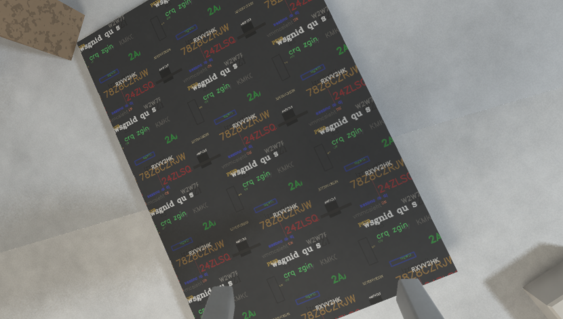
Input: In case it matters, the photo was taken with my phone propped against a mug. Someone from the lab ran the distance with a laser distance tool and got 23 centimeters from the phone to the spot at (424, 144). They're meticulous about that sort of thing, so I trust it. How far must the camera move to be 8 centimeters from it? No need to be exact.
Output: 15 centimeters
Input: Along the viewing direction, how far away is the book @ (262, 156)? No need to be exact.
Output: about 22 centimeters
